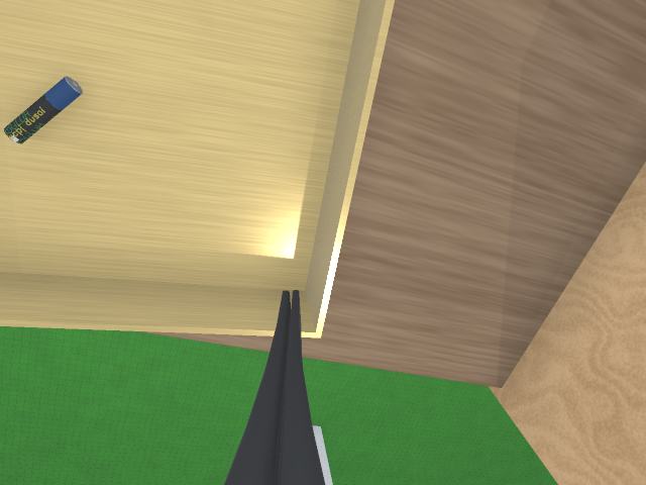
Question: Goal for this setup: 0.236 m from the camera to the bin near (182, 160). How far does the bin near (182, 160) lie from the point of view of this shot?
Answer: ~0.249 m

